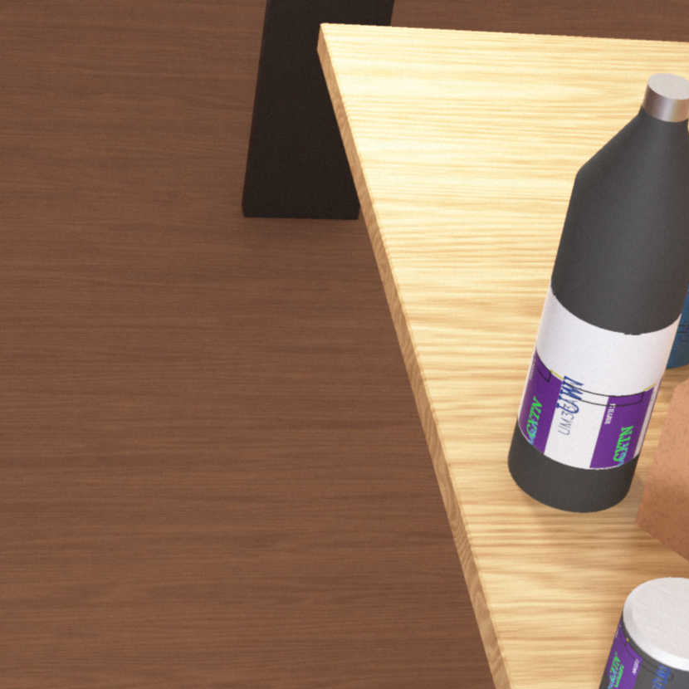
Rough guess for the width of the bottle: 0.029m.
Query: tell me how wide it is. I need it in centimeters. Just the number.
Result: 8.6
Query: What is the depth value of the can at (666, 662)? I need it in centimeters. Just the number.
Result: 114.9
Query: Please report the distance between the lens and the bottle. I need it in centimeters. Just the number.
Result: 129.1
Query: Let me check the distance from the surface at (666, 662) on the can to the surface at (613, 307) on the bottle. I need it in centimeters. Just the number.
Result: 24.9
